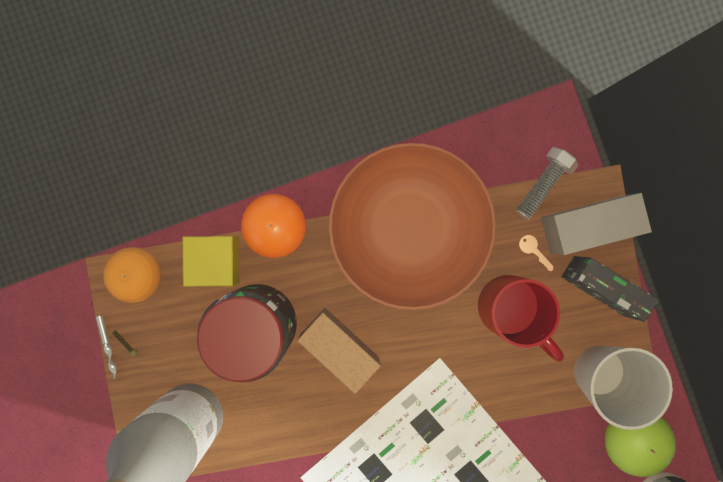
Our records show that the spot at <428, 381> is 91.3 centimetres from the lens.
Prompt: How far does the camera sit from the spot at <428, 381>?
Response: 91.3 centimetres

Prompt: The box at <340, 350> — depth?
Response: 84.7 centimetres

